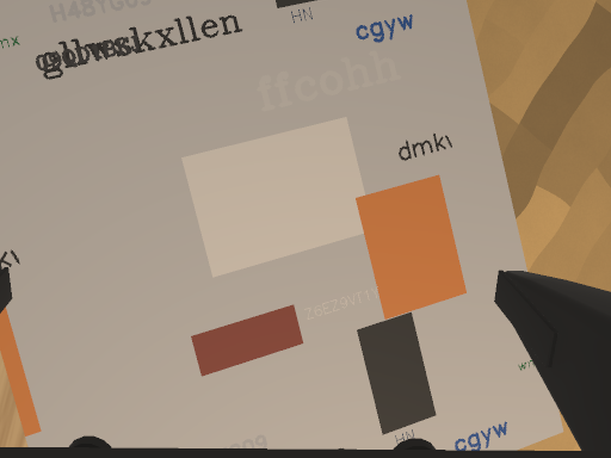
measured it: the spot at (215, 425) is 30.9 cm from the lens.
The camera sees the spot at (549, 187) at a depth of 36 cm.
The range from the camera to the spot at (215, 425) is 30.9 cm.
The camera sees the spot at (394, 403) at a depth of 33.7 cm.
